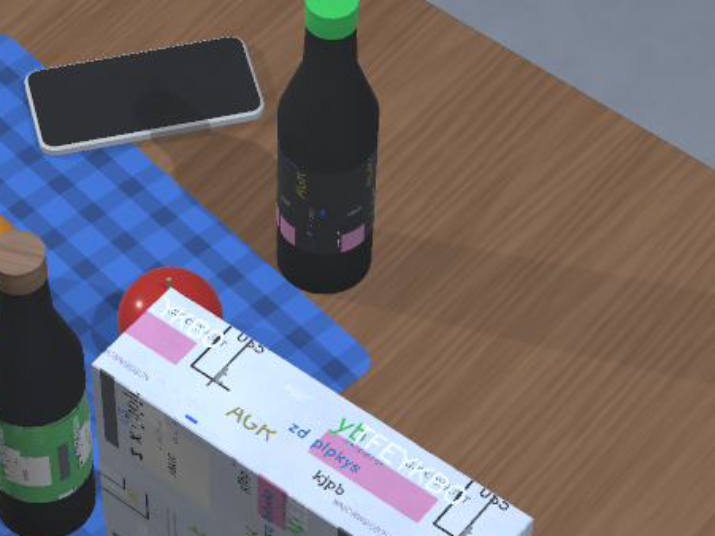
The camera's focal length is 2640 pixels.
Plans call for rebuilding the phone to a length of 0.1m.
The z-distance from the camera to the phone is 1.74m.
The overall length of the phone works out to 0.15m.
